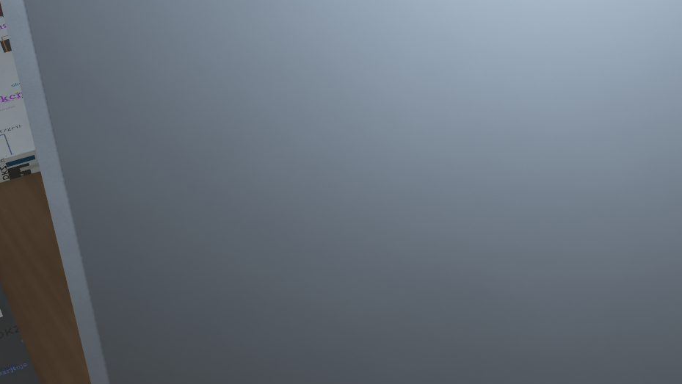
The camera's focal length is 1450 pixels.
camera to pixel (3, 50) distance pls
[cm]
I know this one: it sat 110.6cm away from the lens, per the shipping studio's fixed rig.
110.6cm
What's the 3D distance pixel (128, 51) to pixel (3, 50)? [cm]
Approx. 64.7cm
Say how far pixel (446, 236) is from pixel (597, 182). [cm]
Approx. 6.1cm
